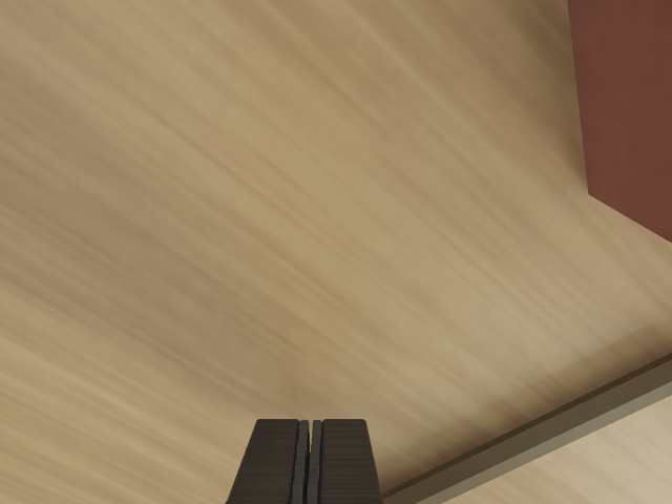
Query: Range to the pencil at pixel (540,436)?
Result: Roughly 0.102 meters.
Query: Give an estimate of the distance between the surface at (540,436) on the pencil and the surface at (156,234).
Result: approx 0.087 meters
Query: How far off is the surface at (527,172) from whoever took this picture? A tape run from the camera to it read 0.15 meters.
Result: 0.15 meters.
